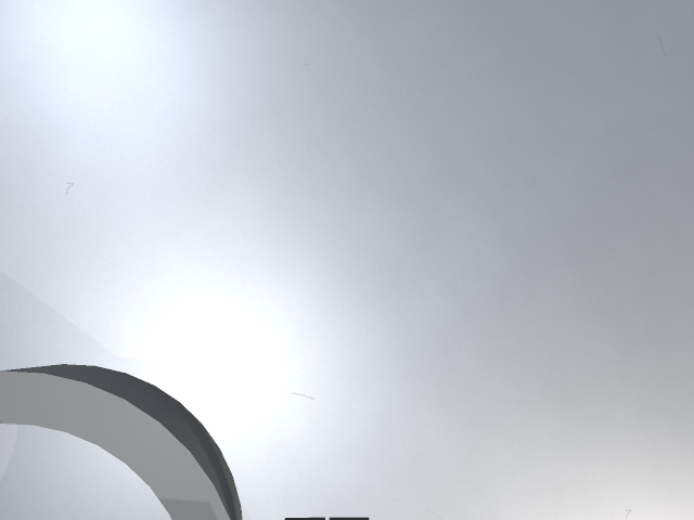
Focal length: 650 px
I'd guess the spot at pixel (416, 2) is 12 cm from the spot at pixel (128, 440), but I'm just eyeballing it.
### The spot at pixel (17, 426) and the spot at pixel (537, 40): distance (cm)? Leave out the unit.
19

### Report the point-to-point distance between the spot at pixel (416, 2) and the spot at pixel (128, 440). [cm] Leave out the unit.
15

